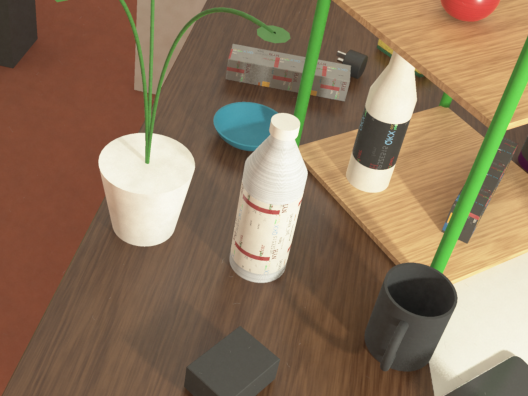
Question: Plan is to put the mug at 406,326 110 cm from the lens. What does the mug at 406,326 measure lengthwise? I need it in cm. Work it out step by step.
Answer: Depth ≈ 81.9 cm
Edge pixels: (391, 368), (429, 266)
Apparent span = sqrt((429 - 391)^2 + (368 - 266)^2) = 109 px
Focal length ≈ 760 px
Physical span = depth * apparent span / focal length = 81.9 * 109 / 760 = 11.7 cm
